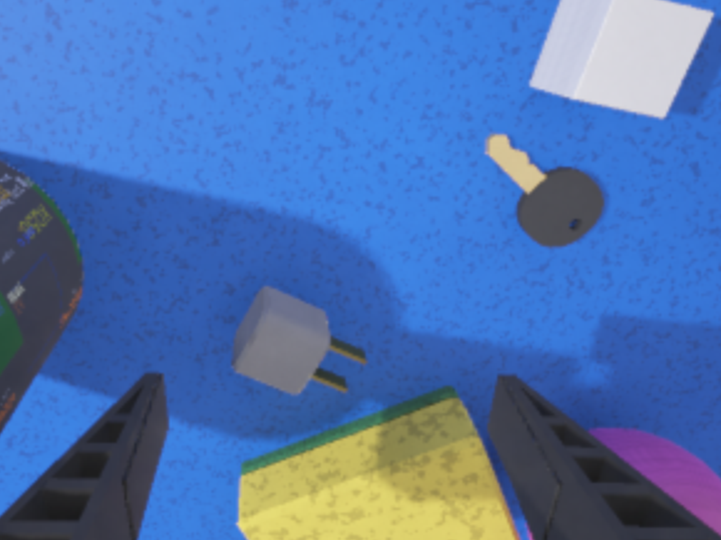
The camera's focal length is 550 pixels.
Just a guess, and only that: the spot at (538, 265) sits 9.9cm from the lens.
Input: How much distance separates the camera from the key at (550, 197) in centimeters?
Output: 17.9
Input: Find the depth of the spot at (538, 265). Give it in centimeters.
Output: 19.4
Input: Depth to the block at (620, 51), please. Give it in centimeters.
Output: 14.1
